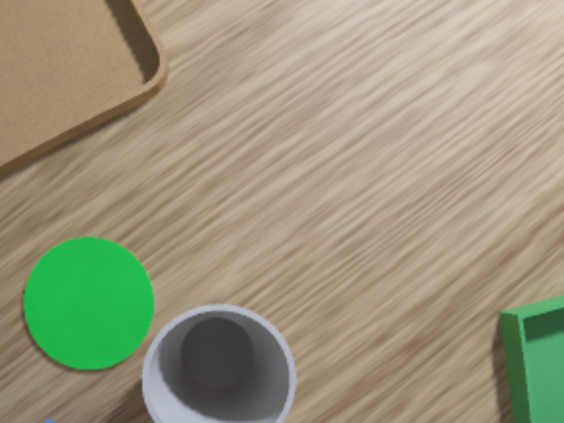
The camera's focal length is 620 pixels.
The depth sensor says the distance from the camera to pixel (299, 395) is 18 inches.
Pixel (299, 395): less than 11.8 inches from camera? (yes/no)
no
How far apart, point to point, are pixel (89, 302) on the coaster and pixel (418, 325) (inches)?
10 inches
